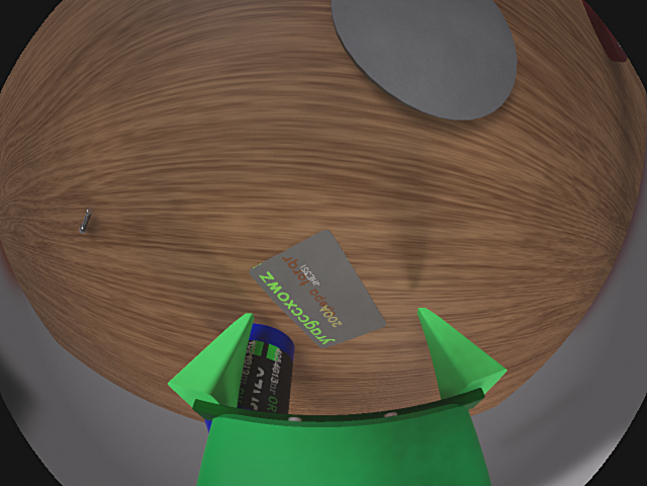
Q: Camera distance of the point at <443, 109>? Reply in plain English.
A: The range from the camera to the point at <443, 109> is 7.8 cm.
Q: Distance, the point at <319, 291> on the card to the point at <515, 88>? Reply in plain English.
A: Straight-line distance, the point at <319, 291> on the card to the point at <515, 88>: 17 cm.
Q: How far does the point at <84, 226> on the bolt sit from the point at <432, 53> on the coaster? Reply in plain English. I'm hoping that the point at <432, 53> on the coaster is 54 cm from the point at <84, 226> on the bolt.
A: From the point at <432, 53> on the coaster to the point at <84, 226> on the bolt it is 25 cm.
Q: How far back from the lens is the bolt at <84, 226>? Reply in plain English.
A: The bolt at <84, 226> sits 10.1 cm from the camera.
